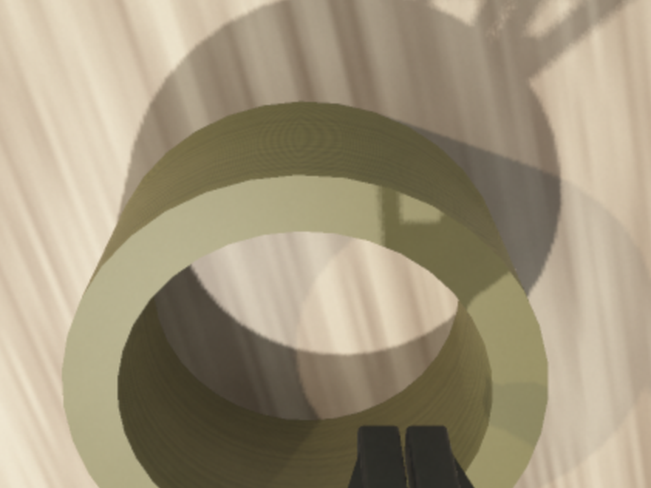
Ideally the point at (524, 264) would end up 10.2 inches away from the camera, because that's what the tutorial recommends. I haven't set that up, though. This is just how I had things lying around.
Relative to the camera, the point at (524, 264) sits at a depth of 9.2 inches.
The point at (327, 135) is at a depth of 7.7 inches.
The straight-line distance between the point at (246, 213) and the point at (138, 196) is 1.6 inches.
